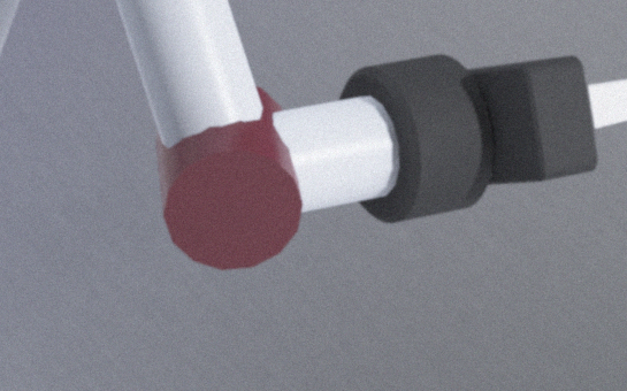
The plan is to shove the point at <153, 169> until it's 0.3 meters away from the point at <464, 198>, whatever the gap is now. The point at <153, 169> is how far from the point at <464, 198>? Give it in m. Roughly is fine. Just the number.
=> 0.4
